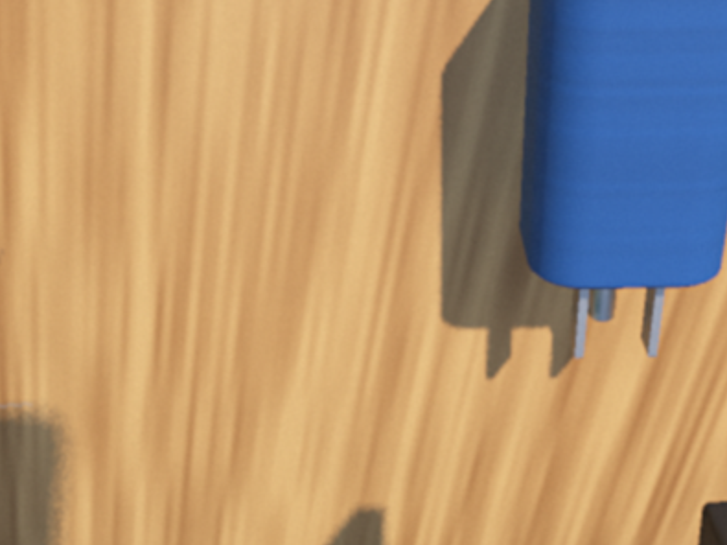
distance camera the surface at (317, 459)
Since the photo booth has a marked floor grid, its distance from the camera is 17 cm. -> 17 cm
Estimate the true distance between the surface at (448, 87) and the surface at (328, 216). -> Approx. 2.6 cm
